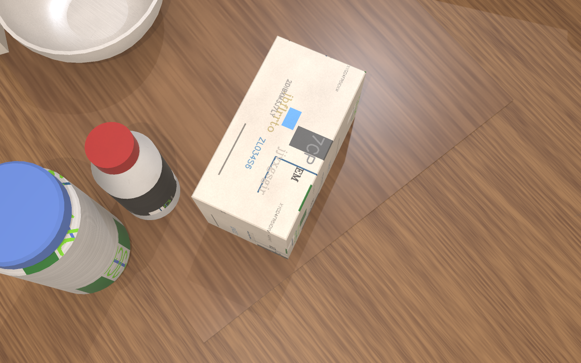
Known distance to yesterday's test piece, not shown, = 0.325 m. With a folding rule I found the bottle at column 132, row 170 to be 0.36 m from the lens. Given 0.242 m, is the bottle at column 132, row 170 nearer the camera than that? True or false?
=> False
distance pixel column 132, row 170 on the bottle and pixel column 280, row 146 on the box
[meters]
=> 0.096
